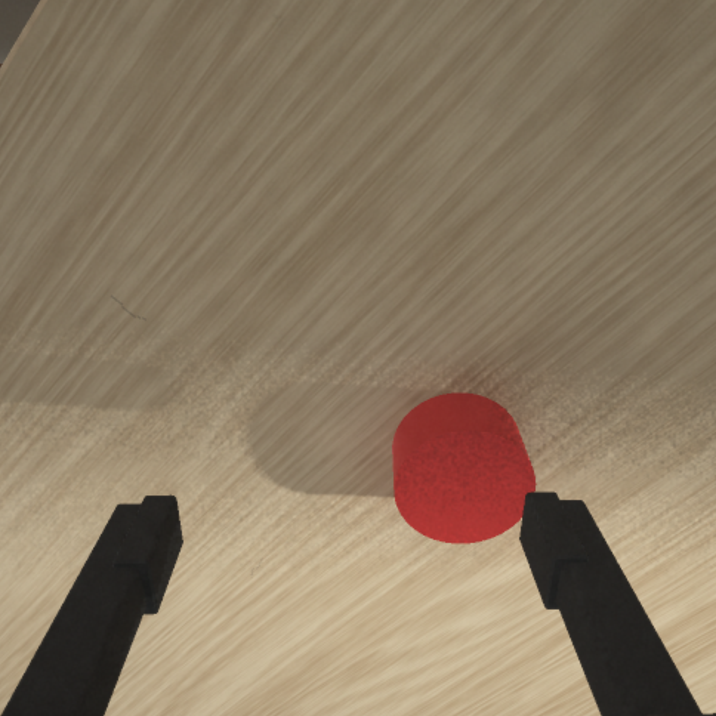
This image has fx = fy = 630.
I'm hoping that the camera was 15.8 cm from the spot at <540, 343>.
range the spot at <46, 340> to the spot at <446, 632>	17.3 cm
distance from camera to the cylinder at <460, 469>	17.6 cm
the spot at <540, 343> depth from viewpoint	18.1 cm
